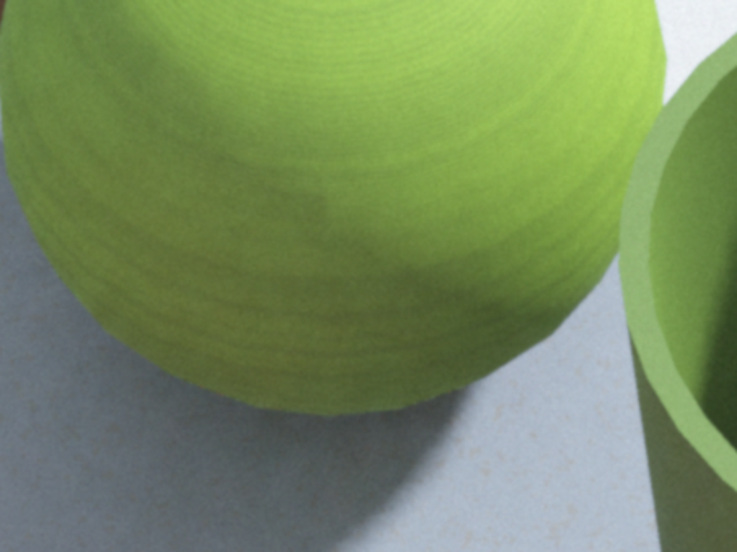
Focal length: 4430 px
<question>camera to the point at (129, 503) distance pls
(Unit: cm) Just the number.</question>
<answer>52.6</answer>
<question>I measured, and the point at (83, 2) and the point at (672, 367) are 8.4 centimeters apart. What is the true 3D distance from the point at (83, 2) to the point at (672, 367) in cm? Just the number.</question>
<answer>8.4</answer>
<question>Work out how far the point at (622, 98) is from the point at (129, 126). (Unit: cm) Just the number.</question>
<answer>5.1</answer>
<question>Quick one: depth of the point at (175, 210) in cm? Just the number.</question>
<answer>44.3</answer>
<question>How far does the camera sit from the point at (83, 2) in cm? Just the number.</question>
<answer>44.8</answer>
